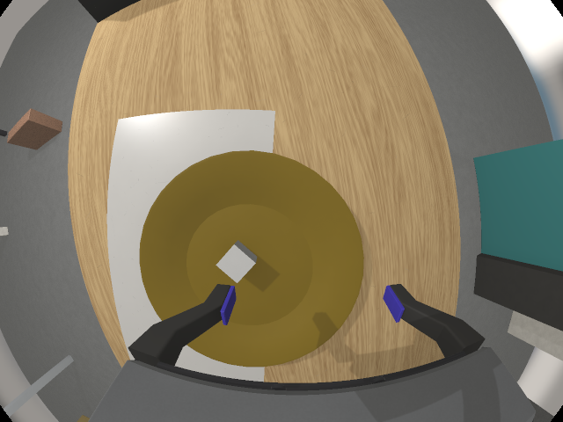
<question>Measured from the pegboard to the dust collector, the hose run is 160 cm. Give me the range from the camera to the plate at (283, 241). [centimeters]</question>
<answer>Around 21.1 cm.</answer>
